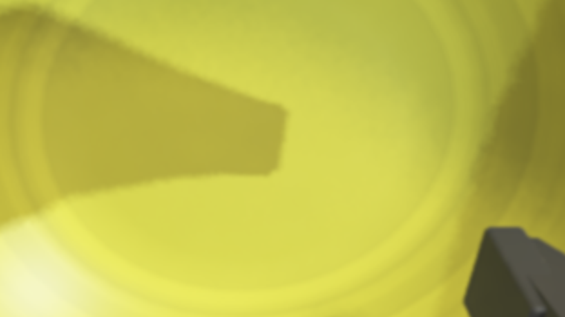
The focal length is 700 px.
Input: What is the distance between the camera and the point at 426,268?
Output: 16.1 cm
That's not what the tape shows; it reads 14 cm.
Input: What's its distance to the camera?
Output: 14 cm
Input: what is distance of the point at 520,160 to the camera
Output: 12.6 cm
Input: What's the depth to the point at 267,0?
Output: 11.2 cm
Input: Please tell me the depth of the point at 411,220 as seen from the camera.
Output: 13.9 cm
